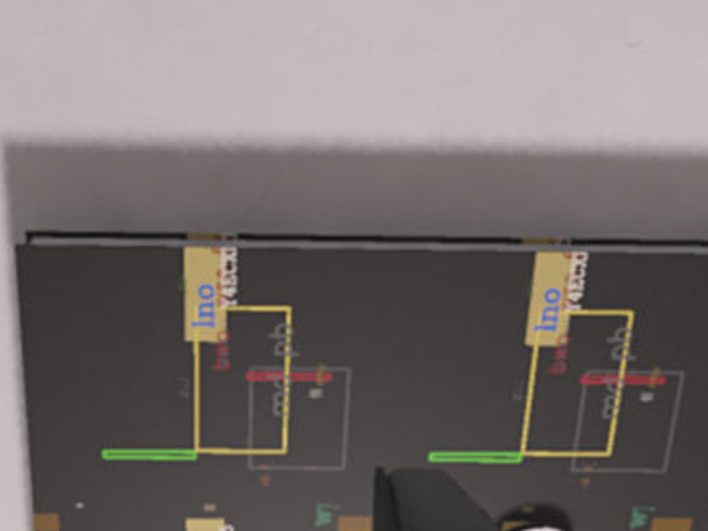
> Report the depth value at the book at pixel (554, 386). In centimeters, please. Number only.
22.7
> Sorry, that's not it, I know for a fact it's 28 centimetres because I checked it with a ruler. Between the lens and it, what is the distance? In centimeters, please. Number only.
28
